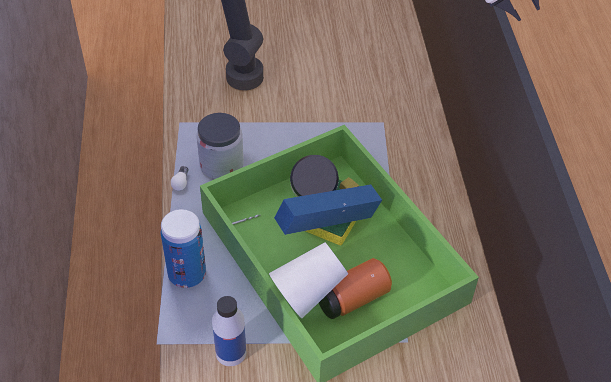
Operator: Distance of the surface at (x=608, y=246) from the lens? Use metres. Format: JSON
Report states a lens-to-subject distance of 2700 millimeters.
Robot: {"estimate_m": 2.7}
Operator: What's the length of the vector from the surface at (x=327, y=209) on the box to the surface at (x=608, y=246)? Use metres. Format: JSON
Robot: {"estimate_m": 1.52}
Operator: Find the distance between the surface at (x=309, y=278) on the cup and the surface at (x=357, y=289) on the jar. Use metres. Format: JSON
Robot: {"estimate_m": 0.11}
